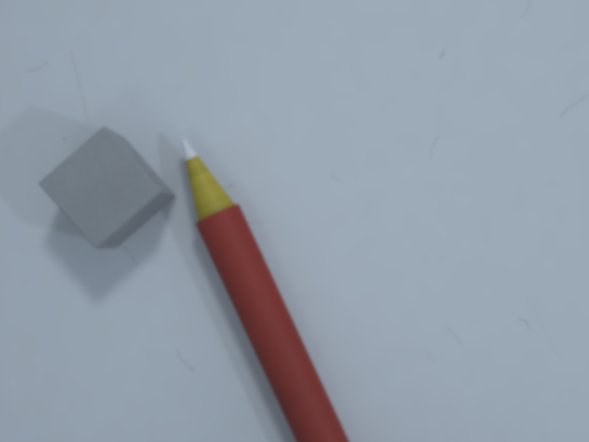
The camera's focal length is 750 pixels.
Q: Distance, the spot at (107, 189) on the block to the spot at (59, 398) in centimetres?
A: 6.8
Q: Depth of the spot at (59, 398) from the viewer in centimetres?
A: 22.2
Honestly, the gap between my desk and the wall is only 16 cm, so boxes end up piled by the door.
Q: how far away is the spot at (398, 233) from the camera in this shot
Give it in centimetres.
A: 22.2
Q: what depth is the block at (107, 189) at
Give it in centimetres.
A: 20
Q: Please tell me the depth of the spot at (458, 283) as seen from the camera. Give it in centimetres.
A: 22.1
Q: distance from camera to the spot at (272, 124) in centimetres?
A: 22.3
